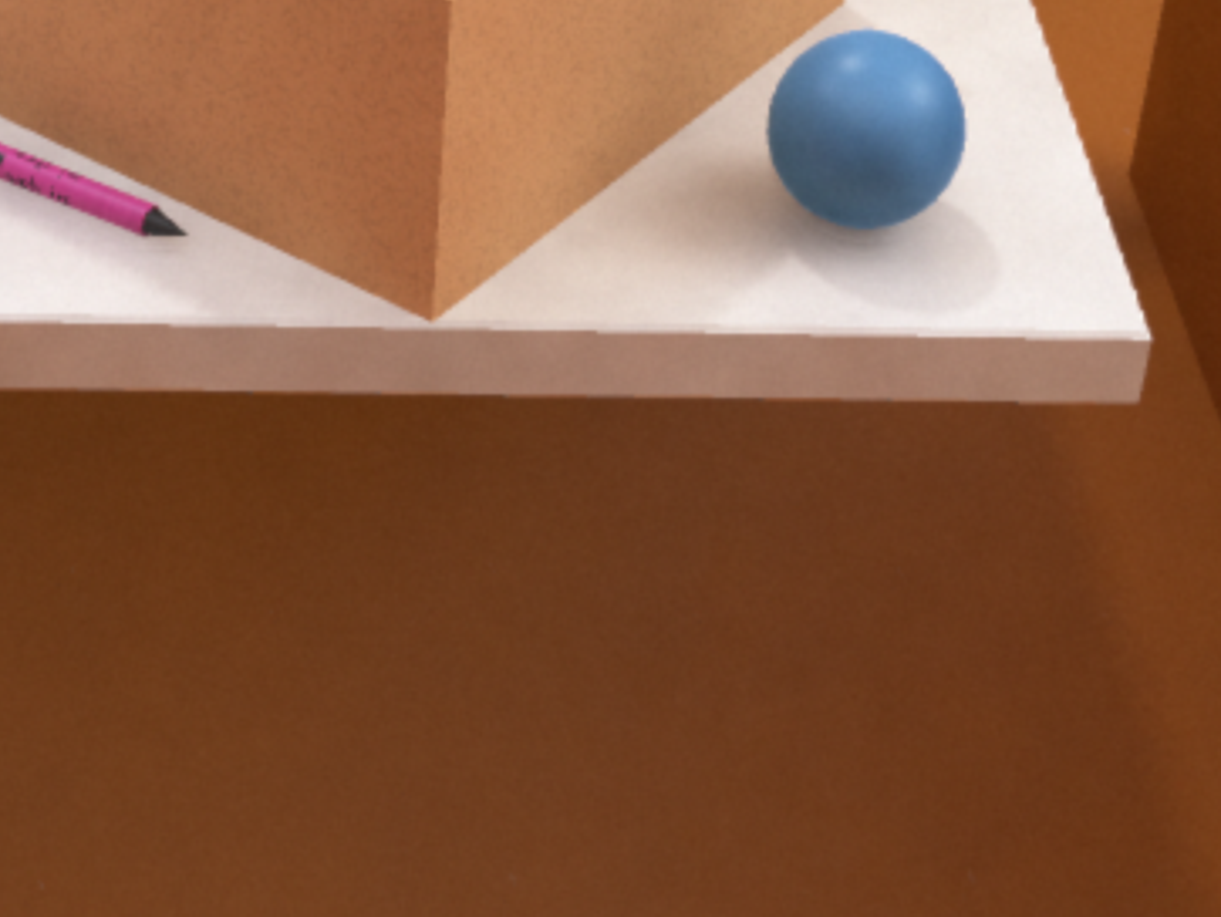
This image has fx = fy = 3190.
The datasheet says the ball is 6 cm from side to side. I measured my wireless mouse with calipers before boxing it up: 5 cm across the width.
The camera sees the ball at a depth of 95 cm.
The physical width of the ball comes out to 6 cm.
